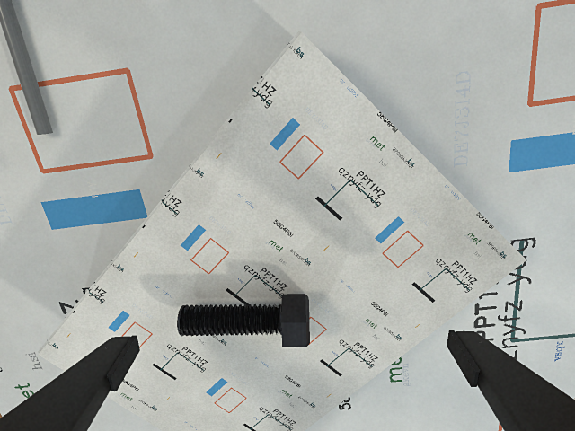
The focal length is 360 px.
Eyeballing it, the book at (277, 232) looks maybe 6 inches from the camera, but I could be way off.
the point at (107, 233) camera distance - 7 inches
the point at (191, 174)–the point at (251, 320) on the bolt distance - 2 inches
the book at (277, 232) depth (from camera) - 5 inches
